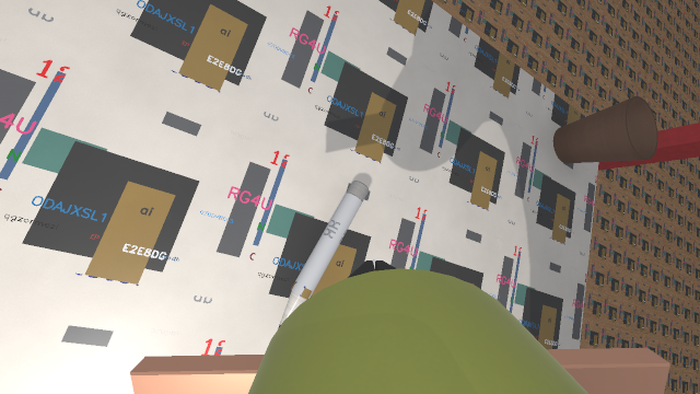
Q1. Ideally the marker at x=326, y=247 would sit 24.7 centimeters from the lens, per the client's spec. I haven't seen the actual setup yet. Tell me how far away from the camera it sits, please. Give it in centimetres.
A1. 22.7

